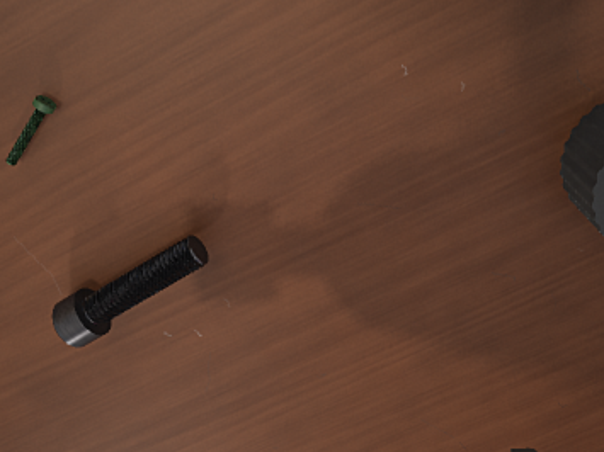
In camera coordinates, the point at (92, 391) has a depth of 21.7 cm.
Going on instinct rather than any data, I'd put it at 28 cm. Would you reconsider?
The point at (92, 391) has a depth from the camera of 21.7 cm.
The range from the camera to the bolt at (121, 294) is 18.6 cm.
